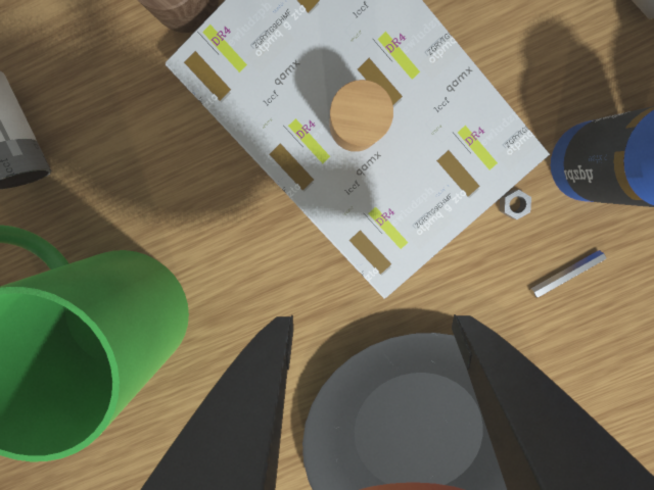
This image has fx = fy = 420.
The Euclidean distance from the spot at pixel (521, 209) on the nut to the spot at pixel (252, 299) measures 7 inches.
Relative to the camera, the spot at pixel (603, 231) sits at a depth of 11 inches.
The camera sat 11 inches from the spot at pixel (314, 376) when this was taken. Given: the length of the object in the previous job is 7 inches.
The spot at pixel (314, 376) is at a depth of 11 inches.
